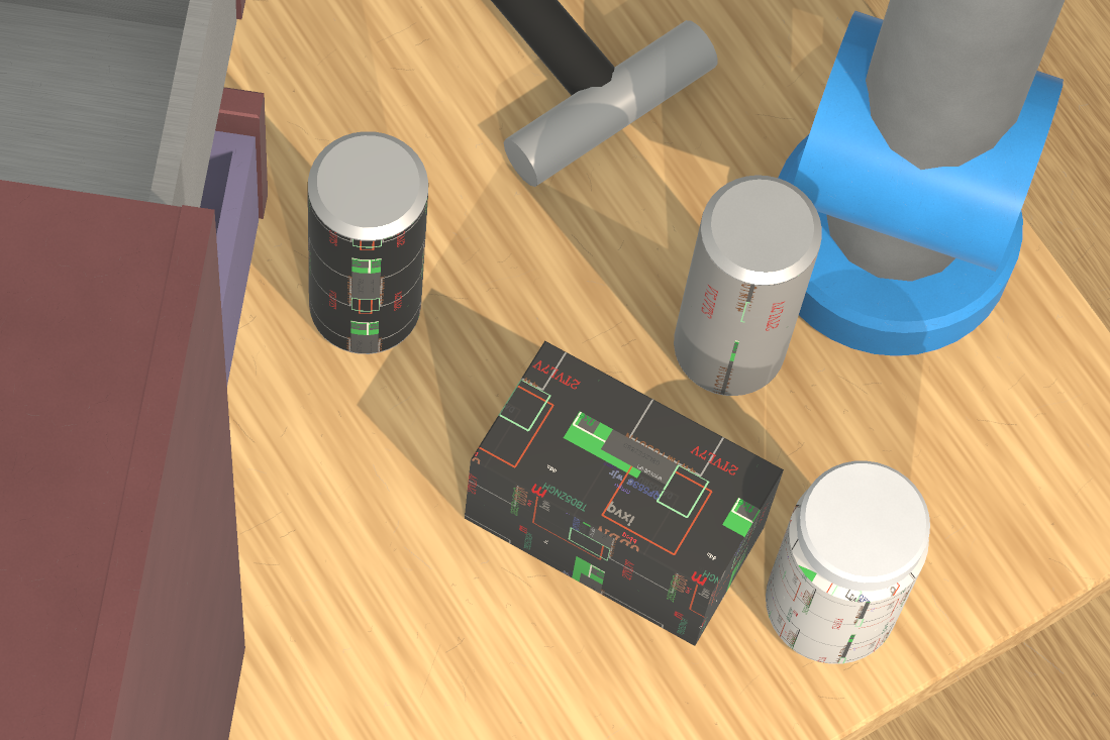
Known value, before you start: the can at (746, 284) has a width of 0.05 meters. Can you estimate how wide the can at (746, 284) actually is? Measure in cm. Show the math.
Real span ≈ 5.0 cm (your figure)
There's nothing to calculate: the width is 5.0 cm.
